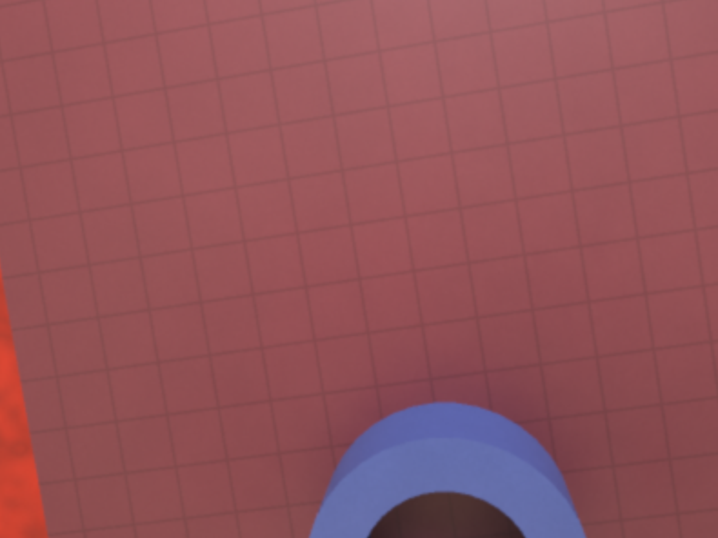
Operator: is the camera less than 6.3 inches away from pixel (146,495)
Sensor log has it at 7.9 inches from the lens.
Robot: no
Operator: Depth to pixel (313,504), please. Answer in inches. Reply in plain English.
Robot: Along the camera's viewing axis, pixel (313,504) is 7.7 inches out.
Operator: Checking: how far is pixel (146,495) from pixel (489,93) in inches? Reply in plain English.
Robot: The distance from pixel (146,495) to pixel (489,93) is 5.6 inches.
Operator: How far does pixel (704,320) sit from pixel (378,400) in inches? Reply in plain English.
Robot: Taking depth into account, pixel (378,400) and pixel (704,320) are 3.4 inches apart.
